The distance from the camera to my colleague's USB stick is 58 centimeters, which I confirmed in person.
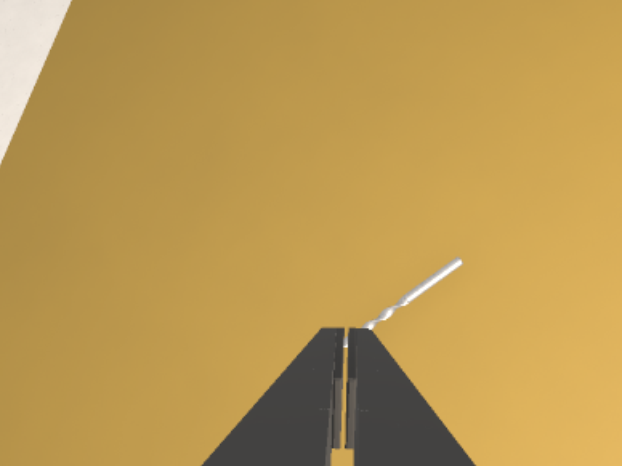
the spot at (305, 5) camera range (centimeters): 29
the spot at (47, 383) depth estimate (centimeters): 26.9
